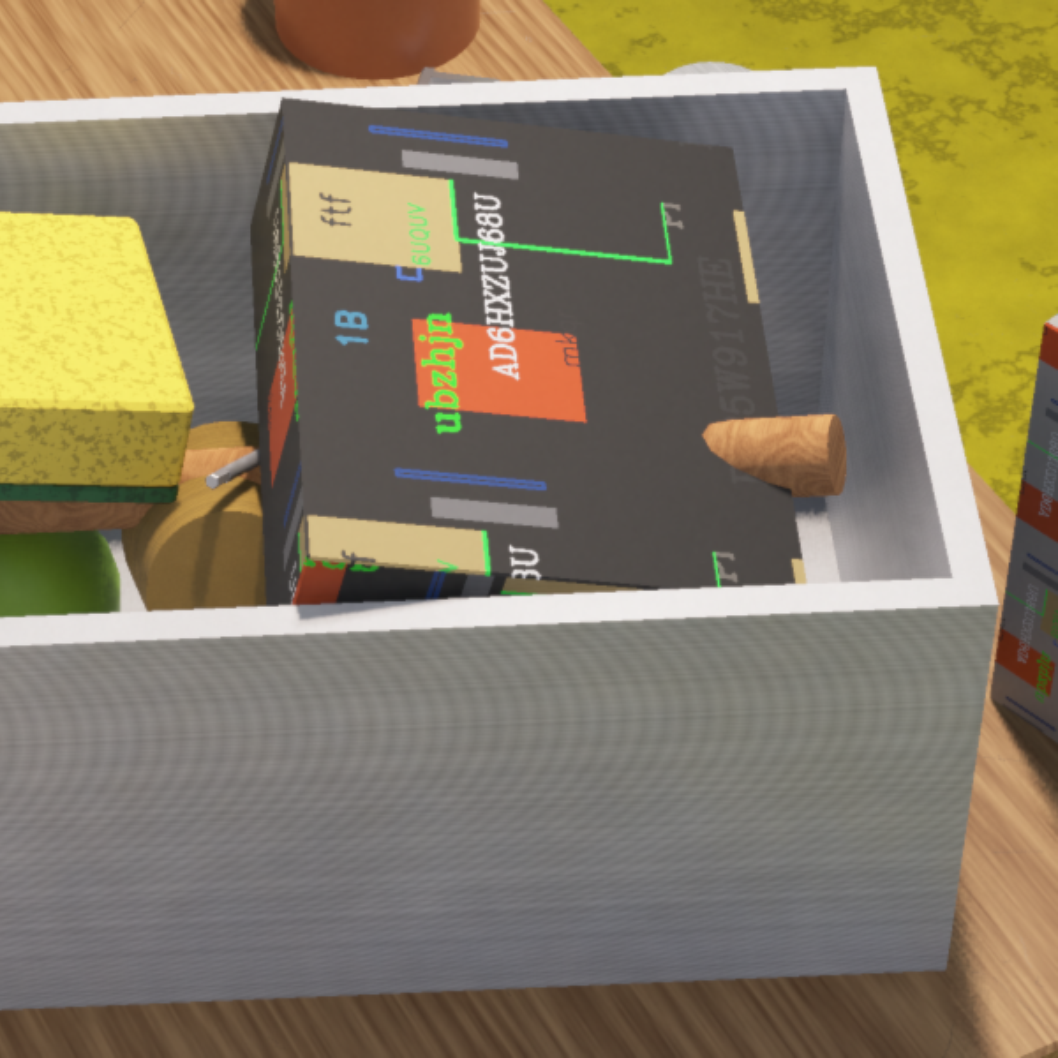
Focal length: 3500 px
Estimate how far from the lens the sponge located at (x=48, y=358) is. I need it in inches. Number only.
43.9
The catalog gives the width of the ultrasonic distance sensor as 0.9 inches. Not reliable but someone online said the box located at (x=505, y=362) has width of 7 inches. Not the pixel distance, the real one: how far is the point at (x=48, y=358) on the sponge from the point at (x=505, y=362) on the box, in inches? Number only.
5.8
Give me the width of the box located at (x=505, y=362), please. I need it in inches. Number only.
6.4
